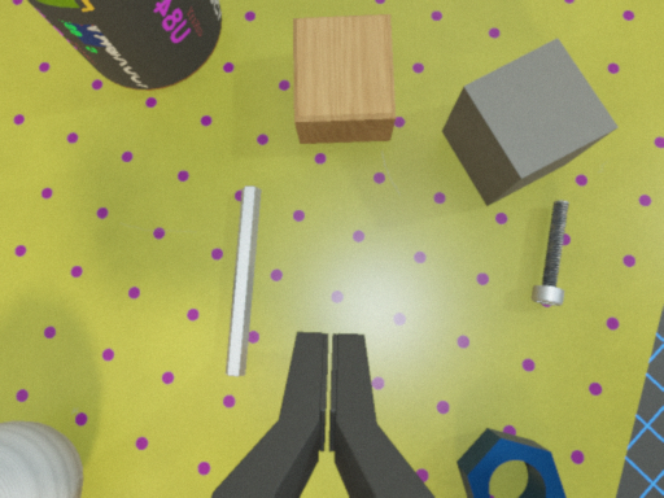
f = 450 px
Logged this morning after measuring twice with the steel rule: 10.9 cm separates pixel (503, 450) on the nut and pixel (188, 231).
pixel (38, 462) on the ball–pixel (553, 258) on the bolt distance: 14.4 cm
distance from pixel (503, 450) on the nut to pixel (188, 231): 10.9 cm
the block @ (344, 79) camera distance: 12.8 cm
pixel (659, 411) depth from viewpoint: 13 cm
